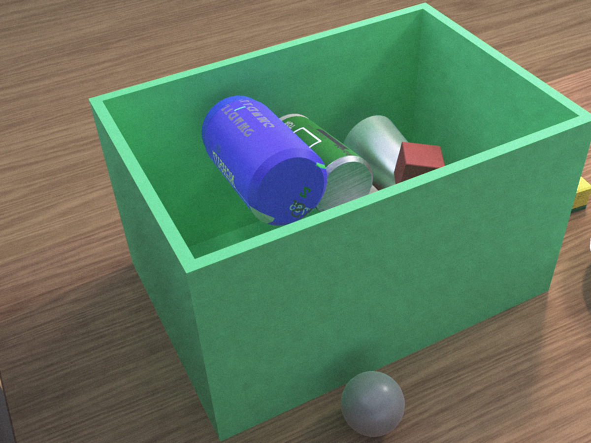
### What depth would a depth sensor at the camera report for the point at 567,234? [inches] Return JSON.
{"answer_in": 33.3}

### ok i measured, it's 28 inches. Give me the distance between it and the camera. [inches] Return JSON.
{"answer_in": 28}

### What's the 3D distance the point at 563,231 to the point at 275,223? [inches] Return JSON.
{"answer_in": 9.6}

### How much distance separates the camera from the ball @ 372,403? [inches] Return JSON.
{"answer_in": 20.8}

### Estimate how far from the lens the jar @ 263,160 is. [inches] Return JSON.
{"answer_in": 20.7}

